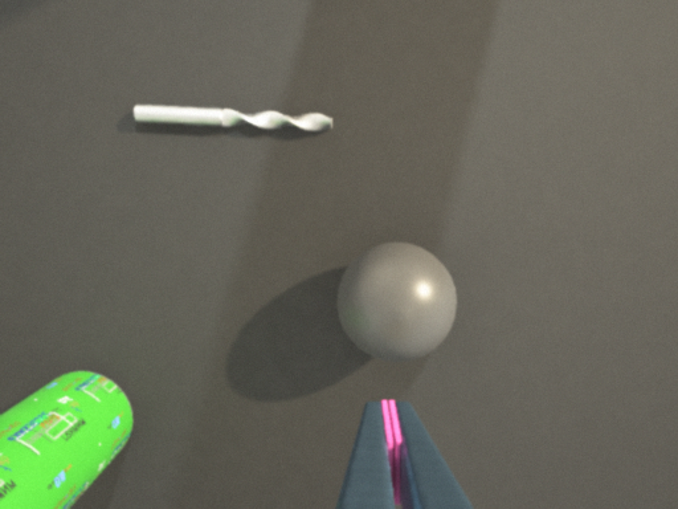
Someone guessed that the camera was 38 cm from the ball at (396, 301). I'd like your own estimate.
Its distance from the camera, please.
21.7 cm
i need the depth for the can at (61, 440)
22.4 cm
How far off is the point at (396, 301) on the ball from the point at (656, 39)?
18.7 cm
